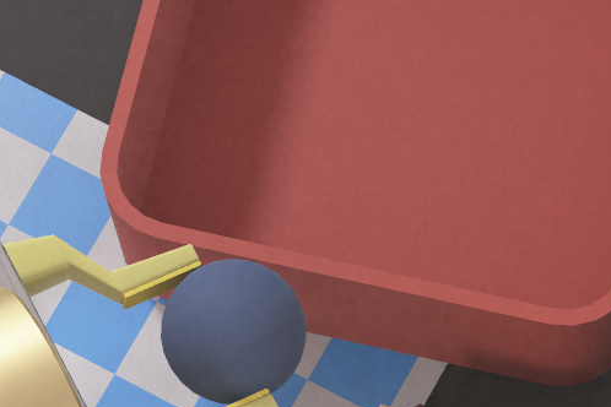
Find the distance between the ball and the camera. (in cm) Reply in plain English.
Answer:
101.6 cm.
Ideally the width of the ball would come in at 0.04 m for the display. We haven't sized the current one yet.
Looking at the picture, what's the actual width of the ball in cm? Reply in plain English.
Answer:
That'd be about 3.9 cm.
